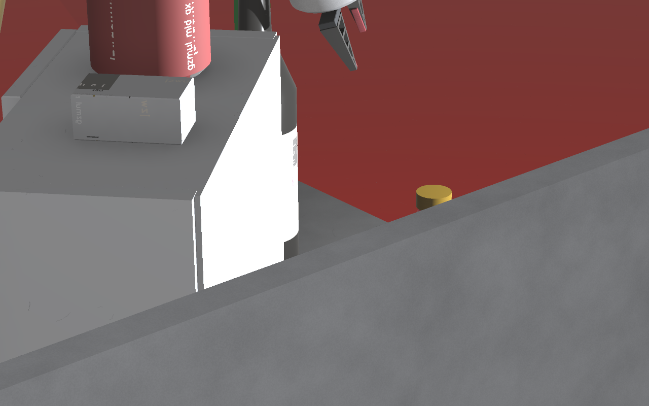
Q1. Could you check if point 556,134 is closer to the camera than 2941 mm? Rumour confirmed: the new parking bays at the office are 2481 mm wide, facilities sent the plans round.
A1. No

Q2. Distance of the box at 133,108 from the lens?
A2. 1112 mm

